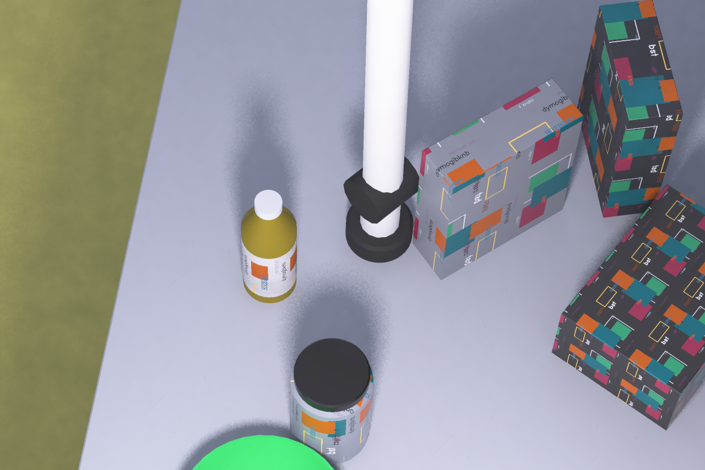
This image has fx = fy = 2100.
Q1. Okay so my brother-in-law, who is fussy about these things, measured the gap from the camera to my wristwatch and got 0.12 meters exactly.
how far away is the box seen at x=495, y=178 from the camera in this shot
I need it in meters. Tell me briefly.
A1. The box seen at x=495, y=178 sits about 2.27 meters away.

